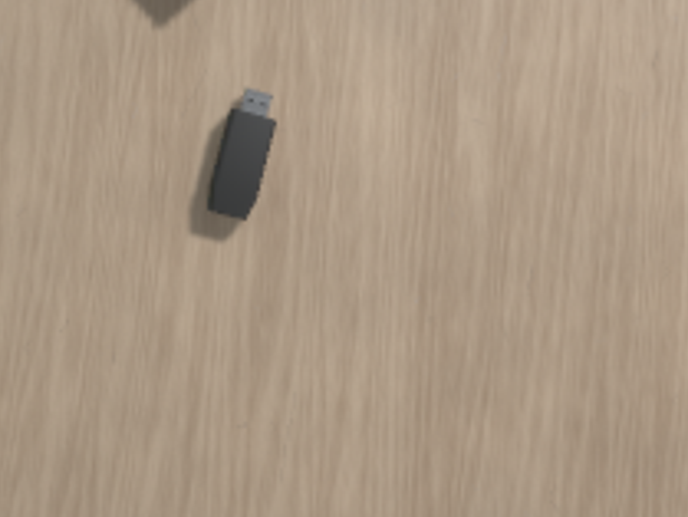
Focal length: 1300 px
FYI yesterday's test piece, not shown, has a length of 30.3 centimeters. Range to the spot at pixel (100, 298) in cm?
~36 centimeters.
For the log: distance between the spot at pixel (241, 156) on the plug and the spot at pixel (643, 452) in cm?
~14.9 centimeters.
